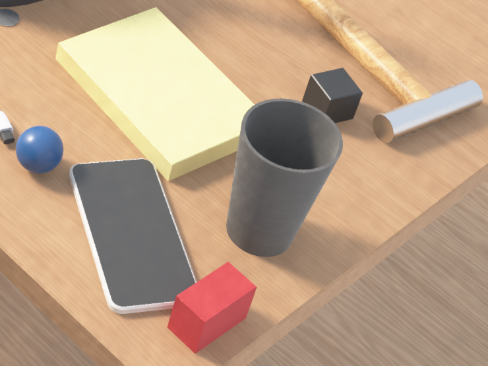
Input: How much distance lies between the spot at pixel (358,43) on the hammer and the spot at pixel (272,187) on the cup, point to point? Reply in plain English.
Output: The segment joining the spot at pixel (358,43) on the hammer and the spot at pixel (272,187) on the cup has a length of 29.6 centimetres.
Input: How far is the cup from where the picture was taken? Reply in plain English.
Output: The range from the camera to the cup is 108.3 centimetres.
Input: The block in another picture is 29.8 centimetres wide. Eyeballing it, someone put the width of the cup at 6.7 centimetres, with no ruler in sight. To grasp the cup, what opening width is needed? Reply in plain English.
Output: Measured across, the cup comes to 7 centimetres.
